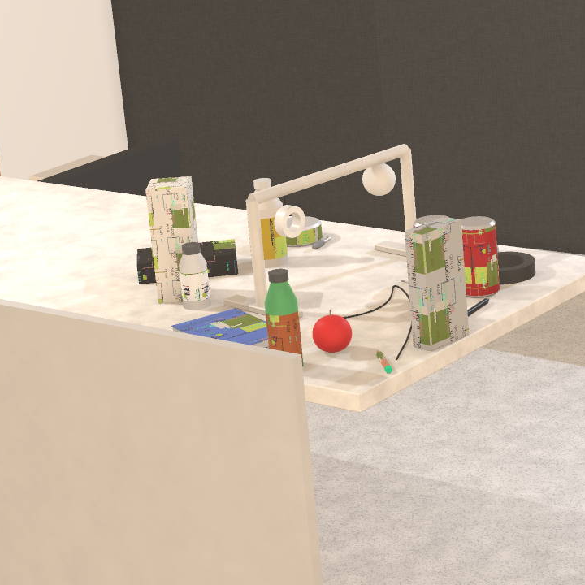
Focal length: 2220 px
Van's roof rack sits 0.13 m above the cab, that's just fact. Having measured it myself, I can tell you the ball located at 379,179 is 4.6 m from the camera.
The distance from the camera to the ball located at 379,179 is 4.6 m.
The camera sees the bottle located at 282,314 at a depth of 4.1 m.
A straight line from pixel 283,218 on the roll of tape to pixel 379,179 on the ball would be 0.3 m long.
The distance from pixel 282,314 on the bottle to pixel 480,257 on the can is 0.5 m.
